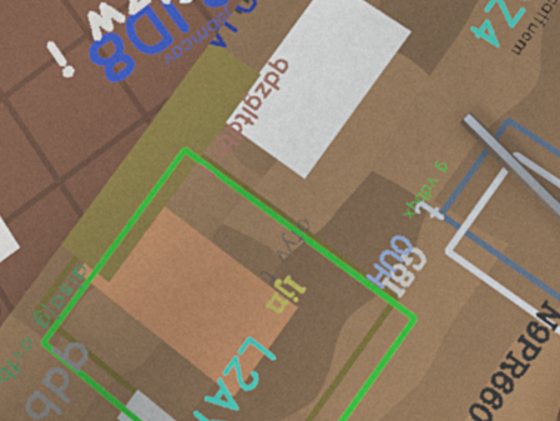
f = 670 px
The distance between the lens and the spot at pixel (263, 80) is 17.8 cm.
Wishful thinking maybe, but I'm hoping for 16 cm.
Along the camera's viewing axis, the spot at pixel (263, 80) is 17.8 cm out.
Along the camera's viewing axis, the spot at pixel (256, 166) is 17.6 cm out.
